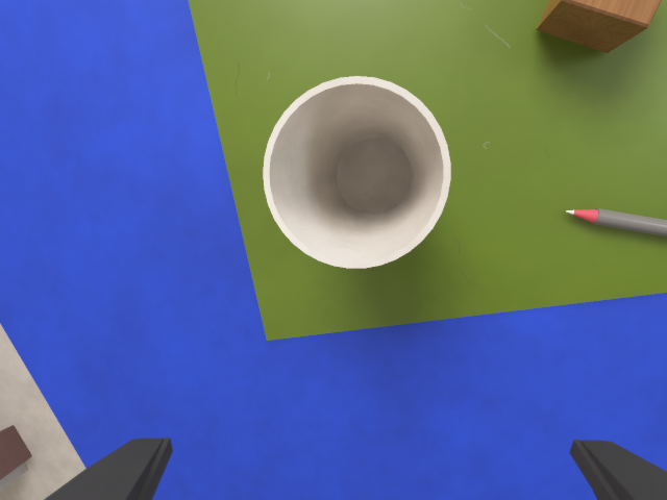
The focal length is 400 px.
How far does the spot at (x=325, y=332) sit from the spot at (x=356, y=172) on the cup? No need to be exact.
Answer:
It comes to 12 centimetres.
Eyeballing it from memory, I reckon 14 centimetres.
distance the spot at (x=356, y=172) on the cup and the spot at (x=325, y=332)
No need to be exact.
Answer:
It's about 12 centimetres.
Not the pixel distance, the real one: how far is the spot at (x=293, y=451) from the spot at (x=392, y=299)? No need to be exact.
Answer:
My estimate is 16 centimetres.
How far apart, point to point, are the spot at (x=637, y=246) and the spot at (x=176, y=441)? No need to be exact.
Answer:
About 39 centimetres apart.
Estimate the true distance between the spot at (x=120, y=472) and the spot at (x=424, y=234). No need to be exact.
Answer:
About 14 centimetres apart.
